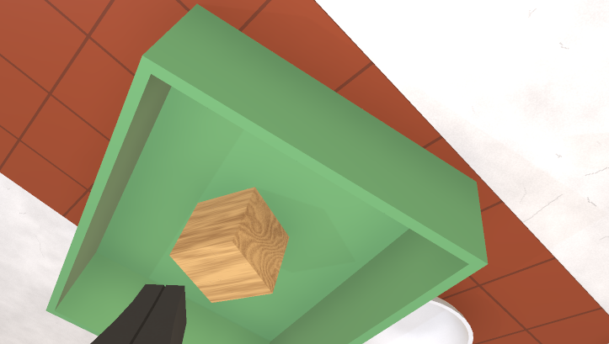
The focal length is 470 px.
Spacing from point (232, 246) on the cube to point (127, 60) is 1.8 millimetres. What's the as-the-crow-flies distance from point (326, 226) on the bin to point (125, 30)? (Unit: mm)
175 millimetres

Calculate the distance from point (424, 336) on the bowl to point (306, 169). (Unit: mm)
180 millimetres

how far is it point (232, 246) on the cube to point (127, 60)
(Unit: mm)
Roughly 125 millimetres. The 1.8 millimetres figure must have the wrong number or unit.

